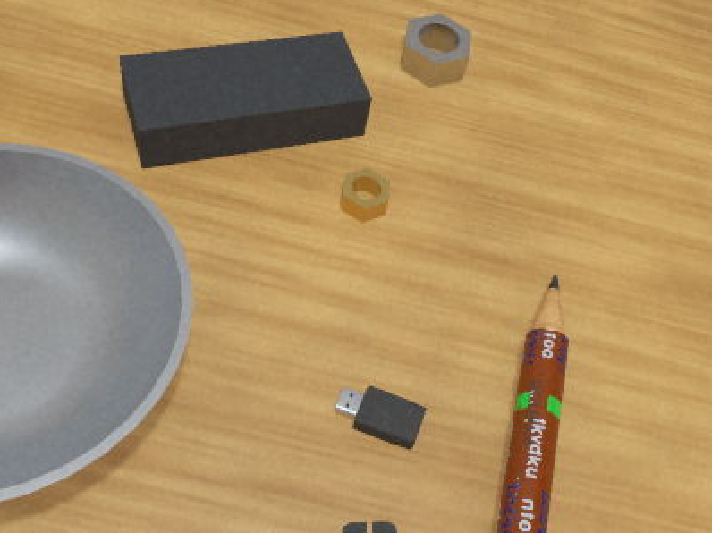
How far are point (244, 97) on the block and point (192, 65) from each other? Around 2.3 centimetres.
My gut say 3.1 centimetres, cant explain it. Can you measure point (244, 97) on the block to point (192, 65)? Around 2.3 centimetres.
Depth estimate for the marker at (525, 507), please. Around 25.1 centimetres.
